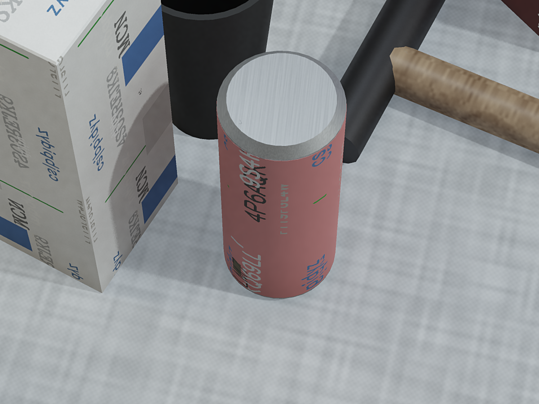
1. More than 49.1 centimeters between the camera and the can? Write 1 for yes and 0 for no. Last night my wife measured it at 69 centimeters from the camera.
1
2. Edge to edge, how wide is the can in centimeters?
5.4
